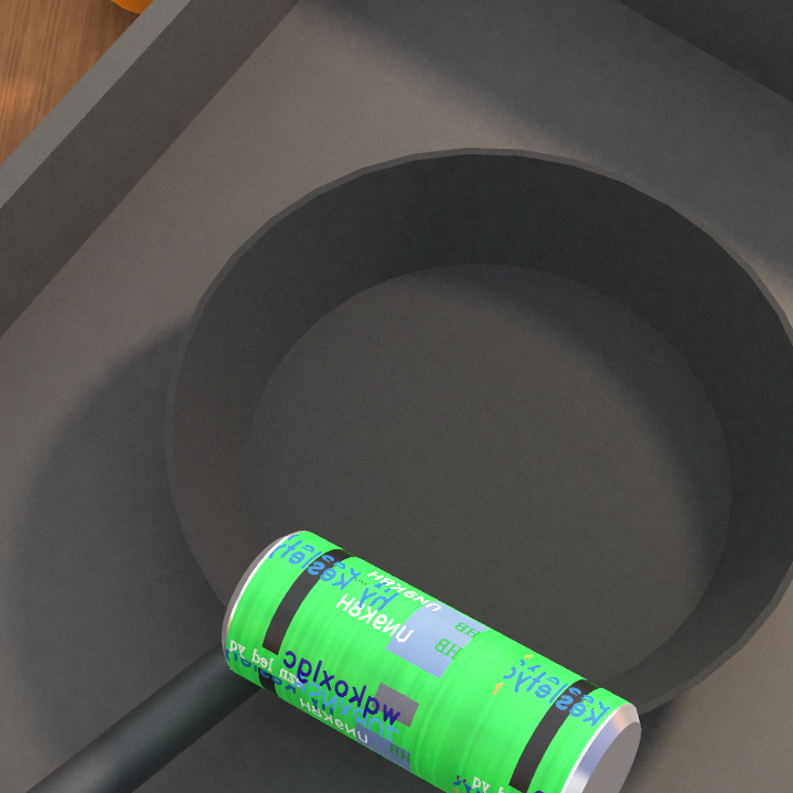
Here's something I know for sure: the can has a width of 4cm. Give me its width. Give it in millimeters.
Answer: 40
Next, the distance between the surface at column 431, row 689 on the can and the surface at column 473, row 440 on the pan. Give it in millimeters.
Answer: 134
